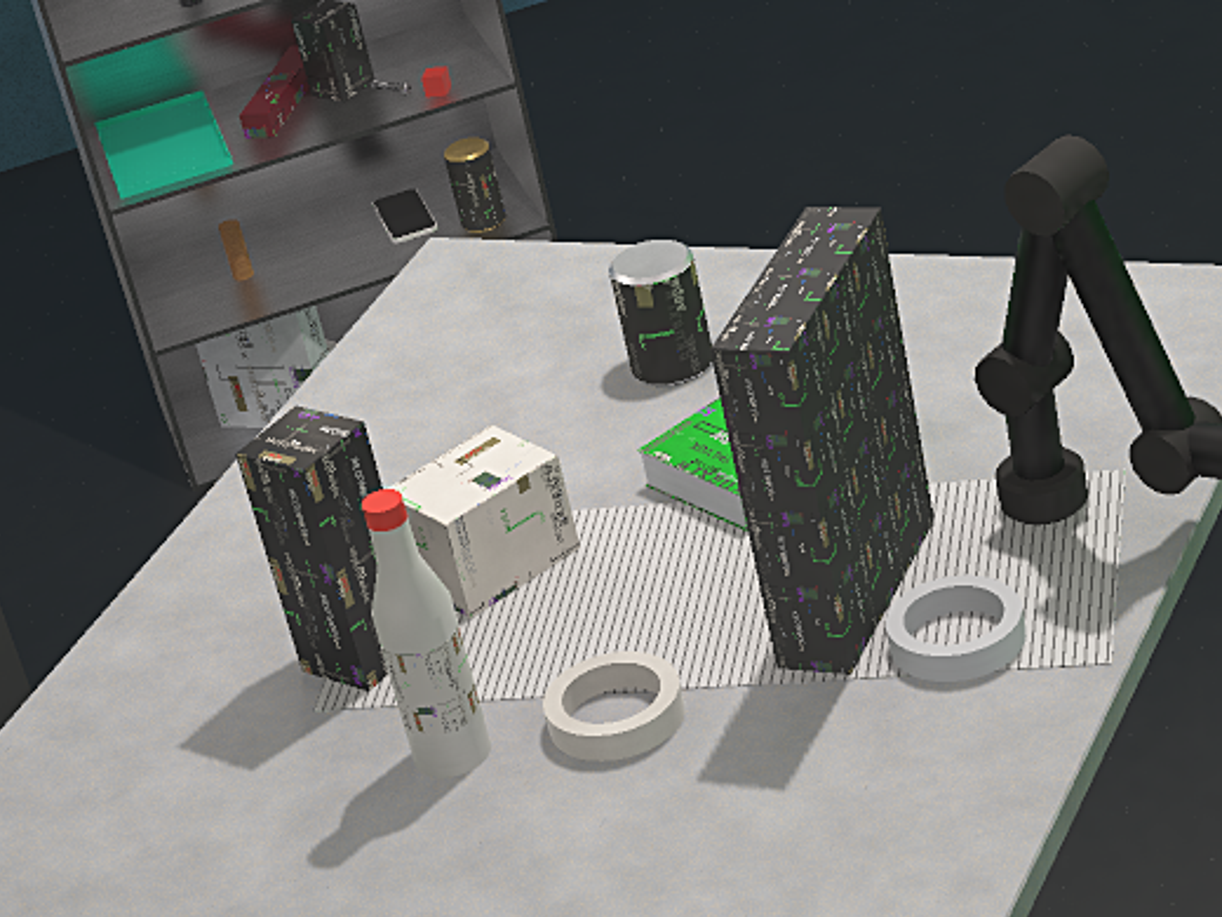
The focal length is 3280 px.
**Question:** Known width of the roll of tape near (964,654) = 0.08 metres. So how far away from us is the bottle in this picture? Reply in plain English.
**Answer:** The depth is 1.86 metres.

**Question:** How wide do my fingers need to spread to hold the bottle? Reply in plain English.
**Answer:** 0.04 metres wide.

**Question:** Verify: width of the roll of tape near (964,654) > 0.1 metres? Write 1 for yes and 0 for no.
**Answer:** 0

